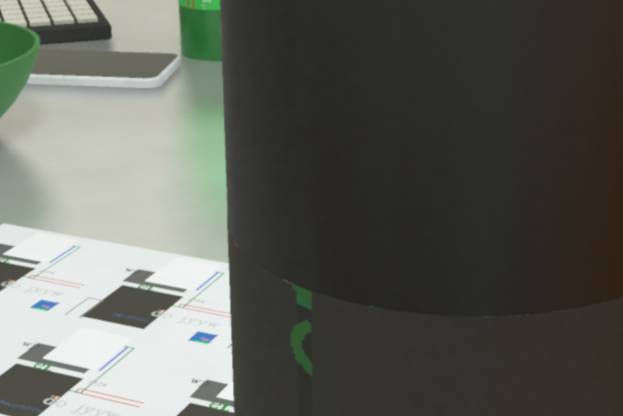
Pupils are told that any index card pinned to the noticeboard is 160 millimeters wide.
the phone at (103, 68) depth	891 millimeters
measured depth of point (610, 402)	207 millimeters
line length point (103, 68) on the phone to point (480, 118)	737 millimeters
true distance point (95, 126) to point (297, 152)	611 millimeters
